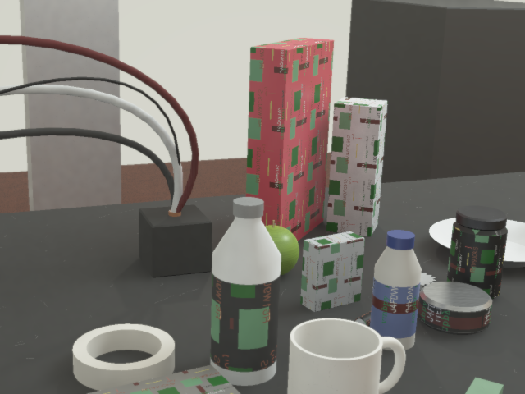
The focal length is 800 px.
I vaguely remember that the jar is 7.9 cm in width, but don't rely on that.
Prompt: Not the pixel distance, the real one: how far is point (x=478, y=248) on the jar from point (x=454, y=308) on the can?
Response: 11.2 cm

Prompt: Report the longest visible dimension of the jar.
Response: 10.3 cm

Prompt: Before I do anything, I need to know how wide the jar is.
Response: 6.5 cm

